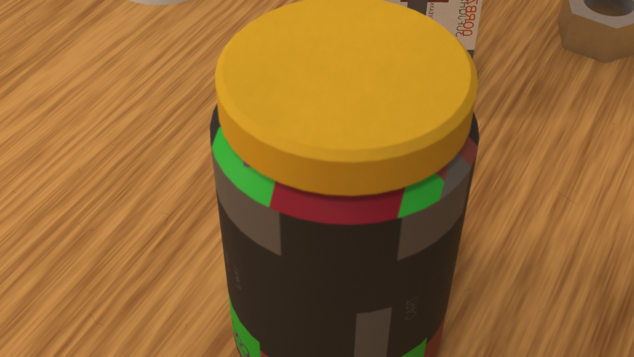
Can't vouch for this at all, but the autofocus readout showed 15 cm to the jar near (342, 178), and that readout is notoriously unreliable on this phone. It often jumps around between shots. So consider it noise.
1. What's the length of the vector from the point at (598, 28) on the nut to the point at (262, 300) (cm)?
24.1
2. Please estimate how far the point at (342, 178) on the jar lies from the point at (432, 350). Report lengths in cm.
9.7
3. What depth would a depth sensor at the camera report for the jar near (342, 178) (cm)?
19.1
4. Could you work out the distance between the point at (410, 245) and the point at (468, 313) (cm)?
9.6
